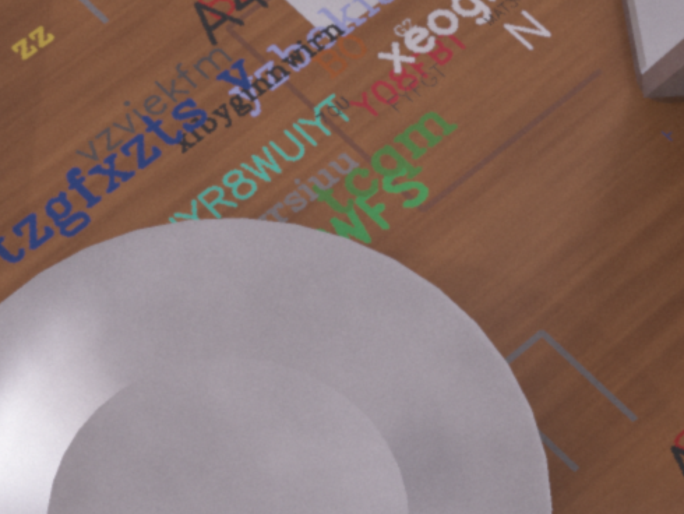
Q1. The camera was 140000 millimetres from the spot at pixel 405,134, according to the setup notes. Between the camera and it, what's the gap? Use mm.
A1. It looks closer to 920 millimetres, so I'd double-check that 140000 millimetres.

